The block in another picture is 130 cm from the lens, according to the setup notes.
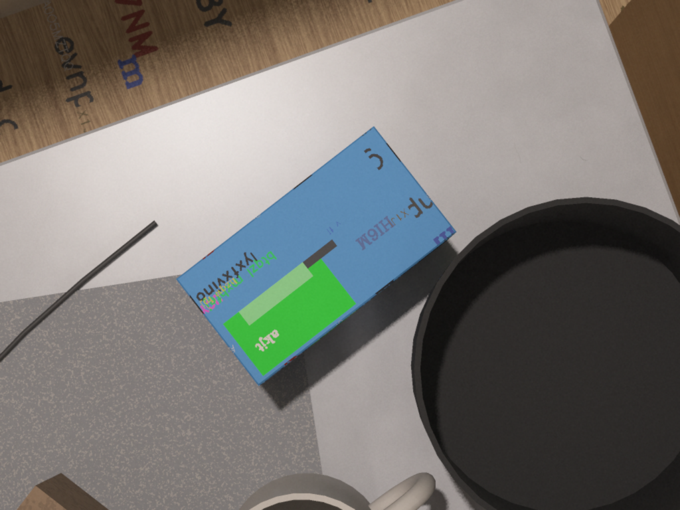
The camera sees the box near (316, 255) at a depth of 81.5 cm.
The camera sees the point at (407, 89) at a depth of 89.5 cm.
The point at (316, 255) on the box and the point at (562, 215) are 13.7 cm apart.
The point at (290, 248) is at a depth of 81.6 cm.
